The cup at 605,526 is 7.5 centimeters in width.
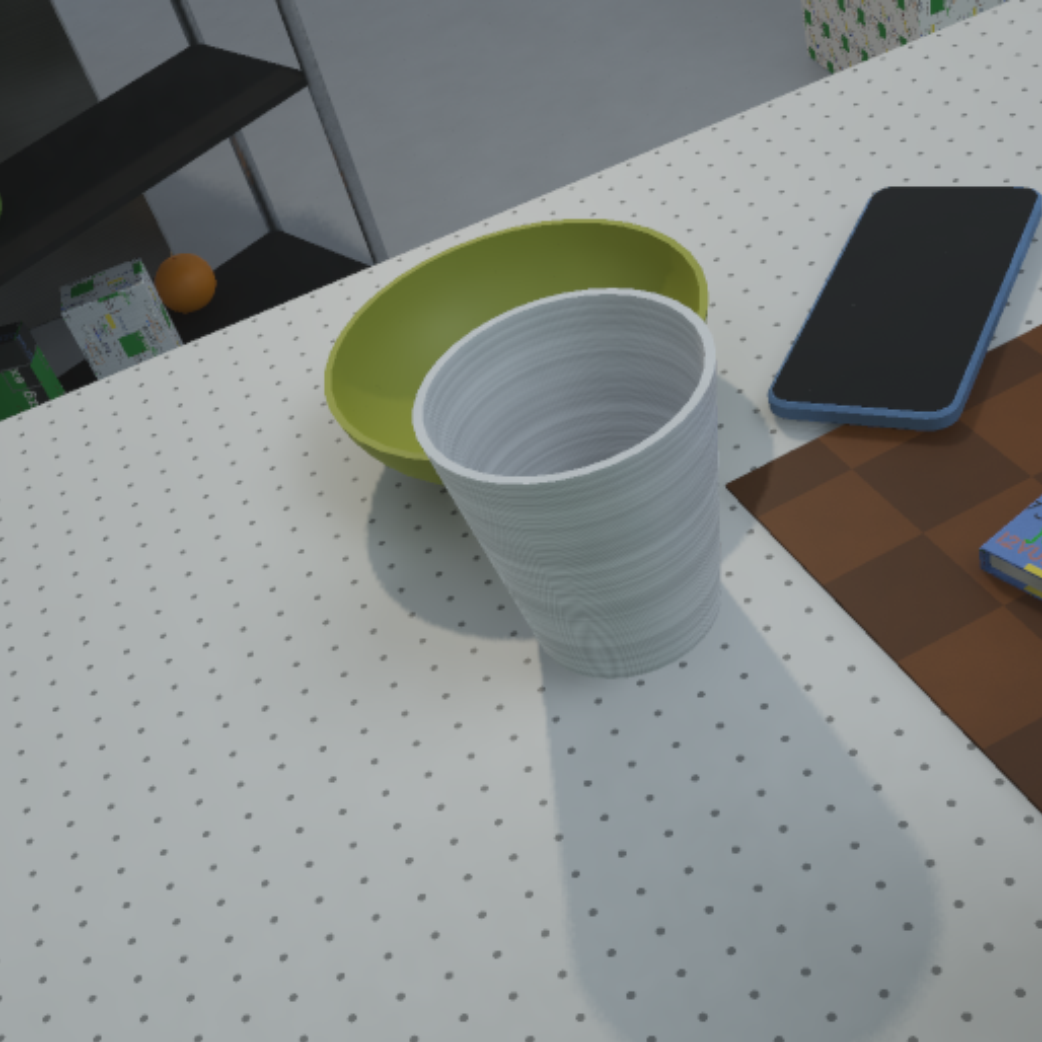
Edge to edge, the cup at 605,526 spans 7.5 centimeters.
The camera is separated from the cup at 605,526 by 39 centimeters.
